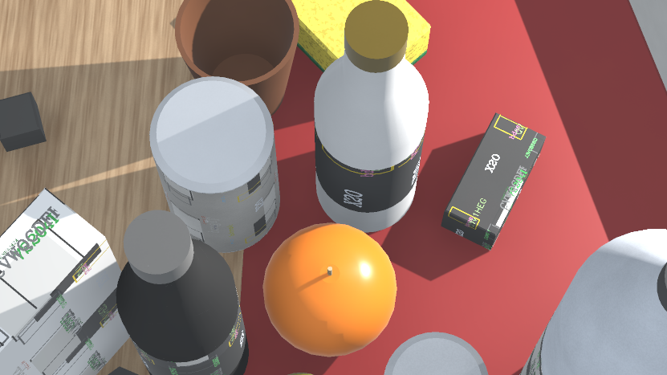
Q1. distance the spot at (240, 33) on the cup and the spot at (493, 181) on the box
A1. 177 mm or so.

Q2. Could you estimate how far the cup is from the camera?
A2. Its depth is about 966 mm.

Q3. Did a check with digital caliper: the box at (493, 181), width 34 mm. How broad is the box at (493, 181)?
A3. From what you told me, 34 mm.

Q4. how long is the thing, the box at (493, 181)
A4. 75 mm end to end.

